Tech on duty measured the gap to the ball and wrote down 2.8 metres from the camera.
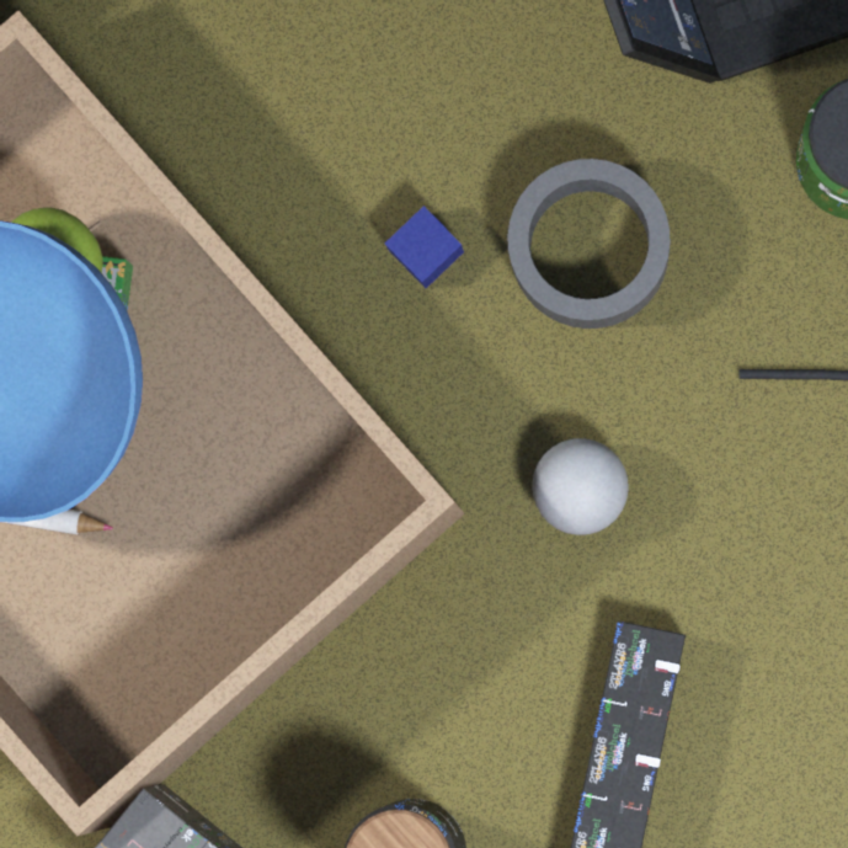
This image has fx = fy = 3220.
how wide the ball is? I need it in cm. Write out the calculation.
Depth = 280.0 cm (from the question)
Endpoints: (533, 492), (627, 480)
Apparent size = √((627 - 533)² + (492 - 480)²) = 95 px
True size = depth × apparent size / focal length = 280.0 × 95 / 3220 = 8.3 cm
